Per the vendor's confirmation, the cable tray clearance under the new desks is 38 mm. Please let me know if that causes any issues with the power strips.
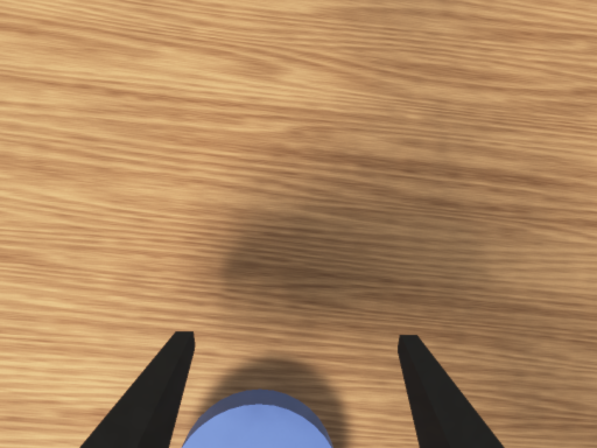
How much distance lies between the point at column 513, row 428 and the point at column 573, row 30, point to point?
200 mm

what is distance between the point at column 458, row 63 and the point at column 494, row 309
122 mm

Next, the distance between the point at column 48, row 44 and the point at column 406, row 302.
206 mm

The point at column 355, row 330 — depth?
179 mm

